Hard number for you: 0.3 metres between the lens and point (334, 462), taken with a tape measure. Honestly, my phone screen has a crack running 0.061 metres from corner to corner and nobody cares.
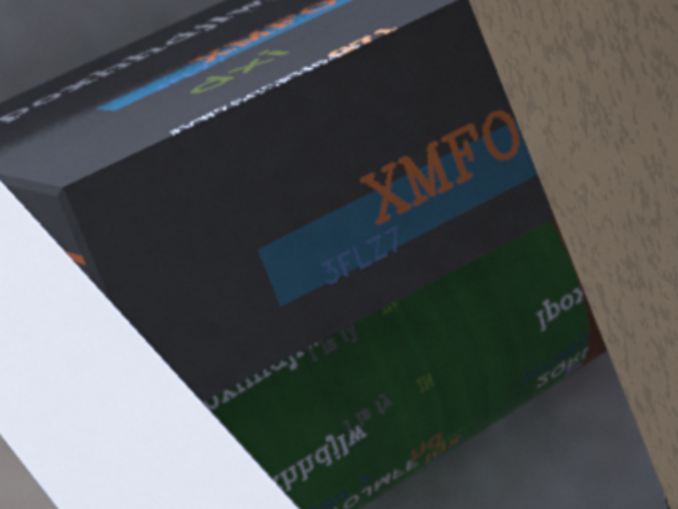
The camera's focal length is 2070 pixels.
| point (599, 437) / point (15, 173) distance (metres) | 0.13 |
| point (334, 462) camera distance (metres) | 0.3 |
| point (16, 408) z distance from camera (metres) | 0.13 |
